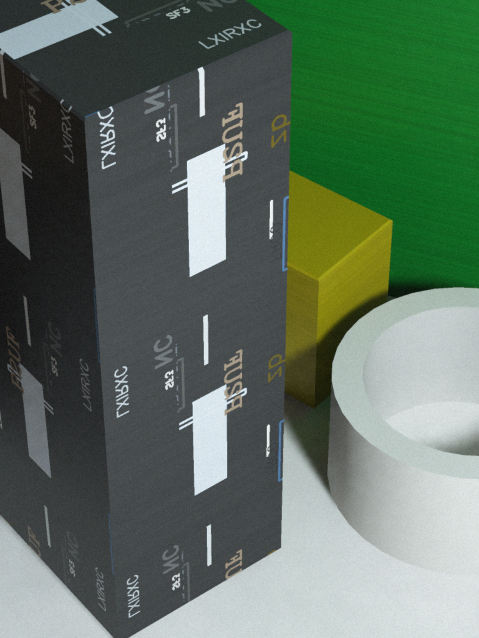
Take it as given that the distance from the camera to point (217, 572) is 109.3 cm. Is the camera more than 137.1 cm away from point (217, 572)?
No
